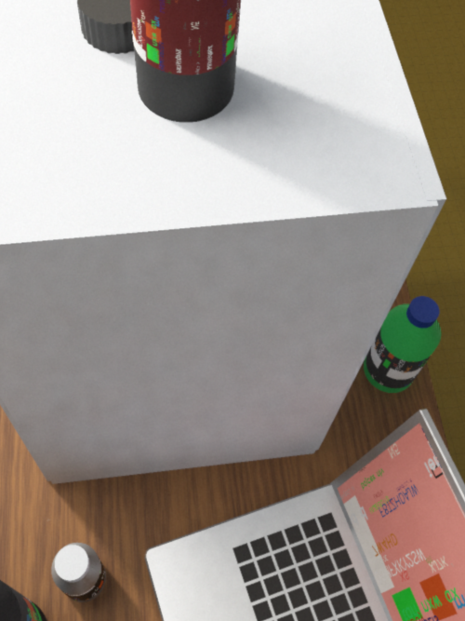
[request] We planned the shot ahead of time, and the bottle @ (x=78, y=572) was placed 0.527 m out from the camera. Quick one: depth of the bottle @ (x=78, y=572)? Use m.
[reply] 0.527
